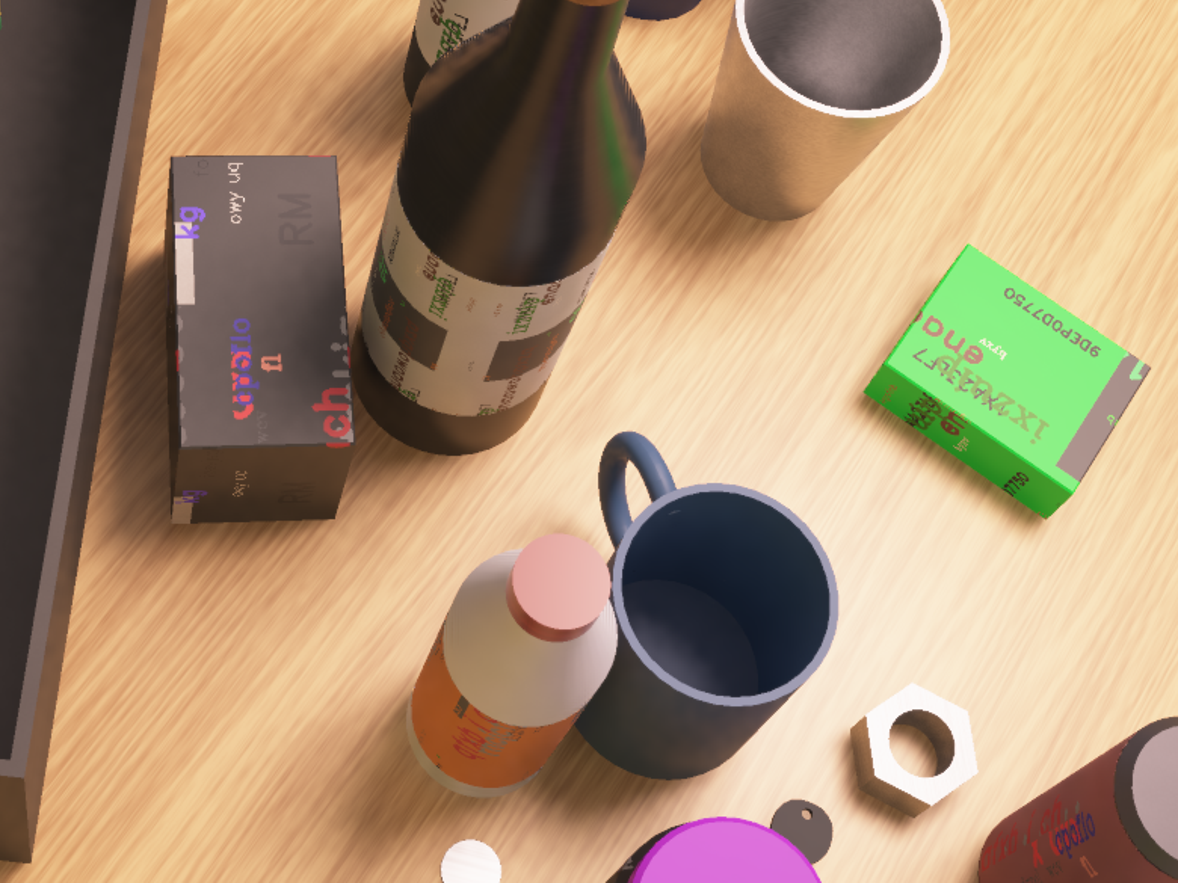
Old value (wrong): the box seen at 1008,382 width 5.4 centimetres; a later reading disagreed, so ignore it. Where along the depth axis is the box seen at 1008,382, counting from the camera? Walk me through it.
True span ≈ 8.5 cm
Opposite edges: (916, 317), (1102, 446)
Span in pixels = sqrt((1102 - 916)^2 + (446 - 317)^2) = 226 px
Focal length ≈ 2340 px
Distance = focal length * true span / span in pixels = 2340 * 8.5 / 226 = 88.0 cm
